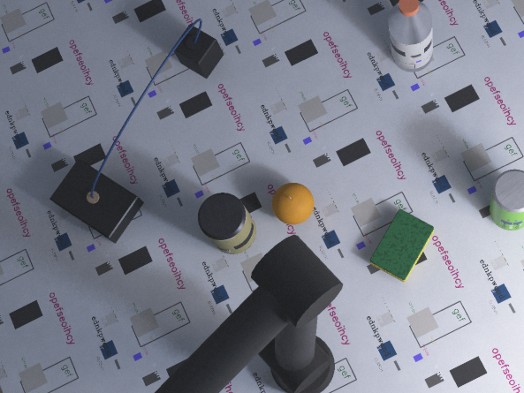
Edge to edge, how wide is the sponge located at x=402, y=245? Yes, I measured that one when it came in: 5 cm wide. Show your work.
Real size = 5.0 cm (from the question)
There's nothing to calculate: the width is 5.0 cm.
